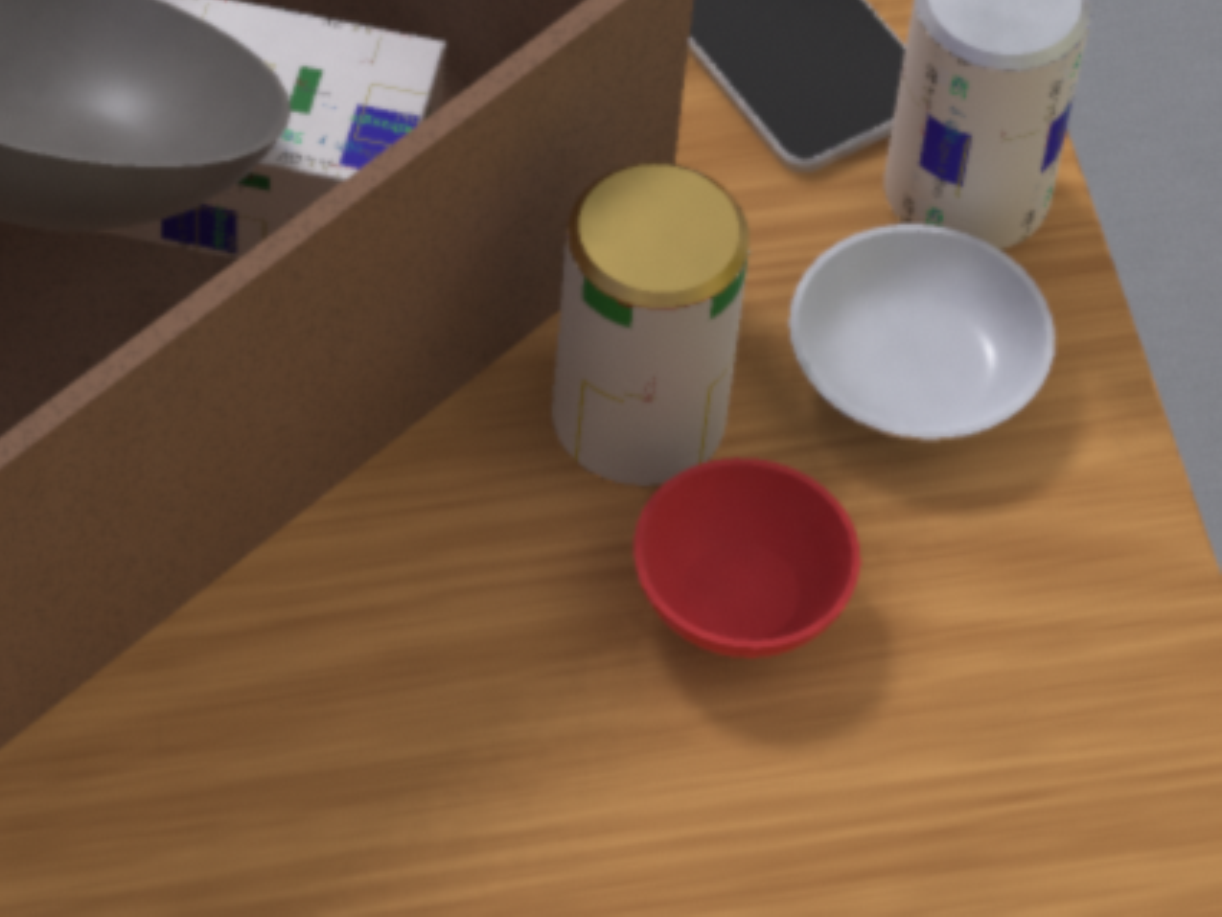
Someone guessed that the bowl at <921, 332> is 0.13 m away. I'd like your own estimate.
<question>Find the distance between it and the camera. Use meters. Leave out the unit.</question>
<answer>1.82</answer>
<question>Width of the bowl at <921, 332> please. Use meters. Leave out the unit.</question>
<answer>0.1</answer>
